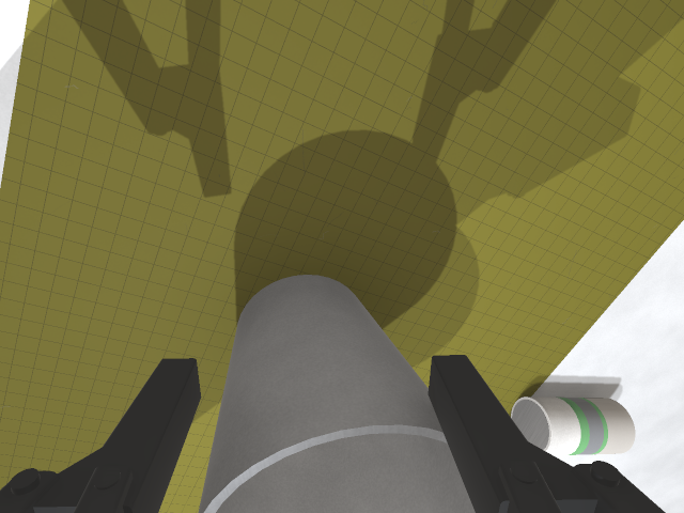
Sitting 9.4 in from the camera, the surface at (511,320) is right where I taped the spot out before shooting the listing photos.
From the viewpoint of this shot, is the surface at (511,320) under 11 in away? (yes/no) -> yes
